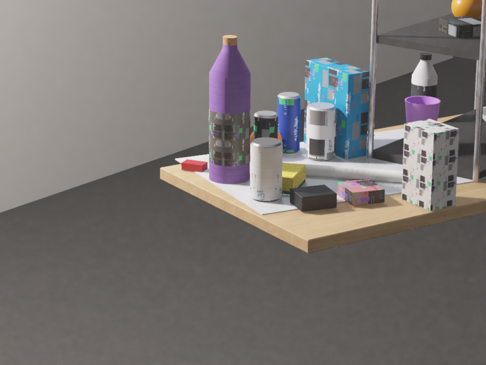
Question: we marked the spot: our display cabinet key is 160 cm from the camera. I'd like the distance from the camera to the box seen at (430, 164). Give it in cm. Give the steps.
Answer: Real size ≈ 18.7 cm
Edges: (428, 210), (432, 119)
Apparent size = sqrt((432 - 428)^2 + (210 - 119)^2) = 91 px
Focal length ≈ 1490 px
Depth = focal length * real size / apparent size = 1490 * 18.7 / 91 = 306.2 cm
